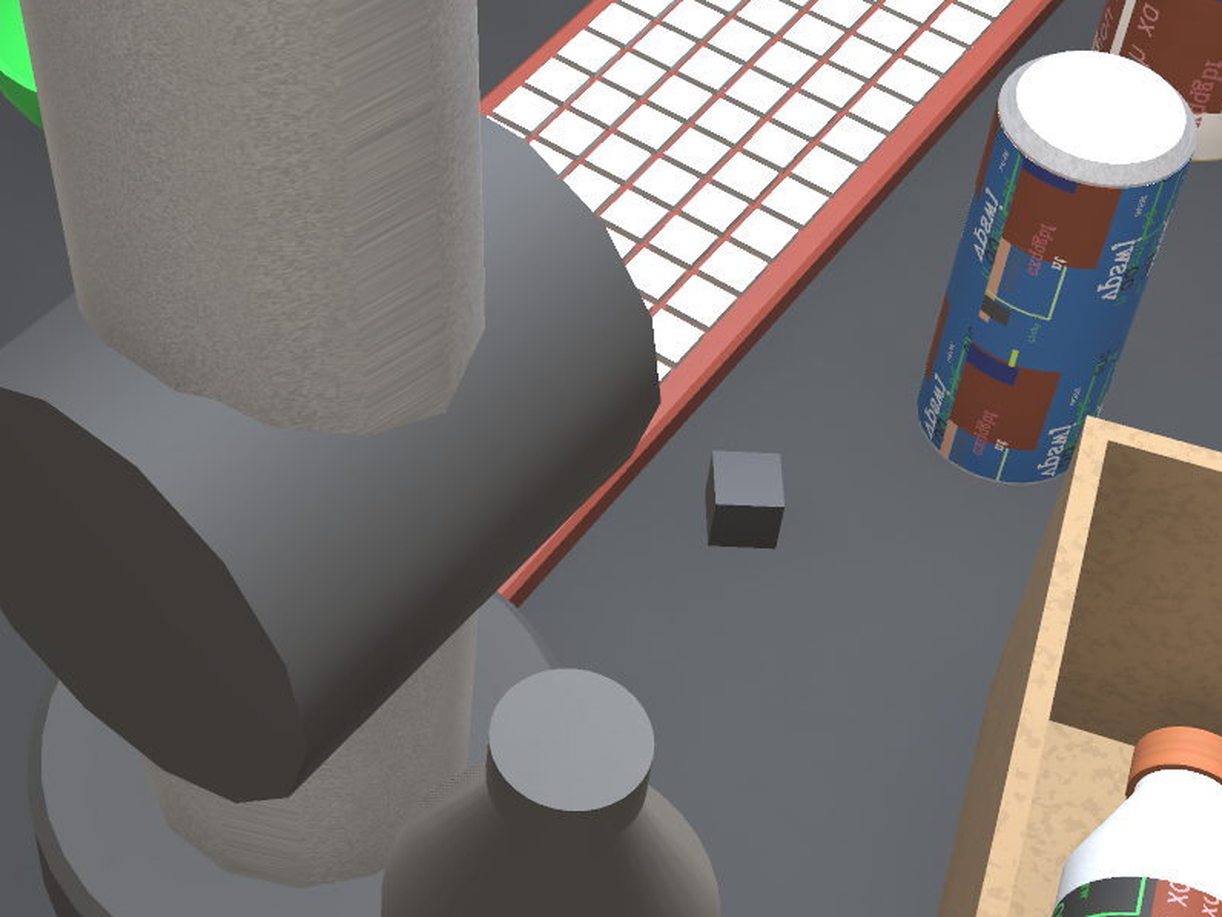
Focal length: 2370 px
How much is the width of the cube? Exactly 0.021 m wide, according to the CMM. 0.021 m
